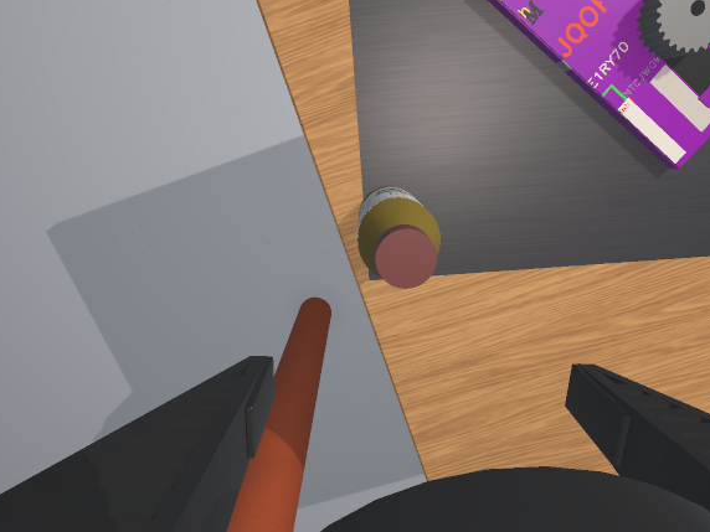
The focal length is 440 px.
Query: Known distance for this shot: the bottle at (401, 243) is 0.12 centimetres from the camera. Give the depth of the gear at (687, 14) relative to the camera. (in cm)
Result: Looks like 27.6 centimetres.
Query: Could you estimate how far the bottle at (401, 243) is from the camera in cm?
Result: Roughly 21.1 centimetres. The 0.12 centimetres figure must have the wrong number or unit.
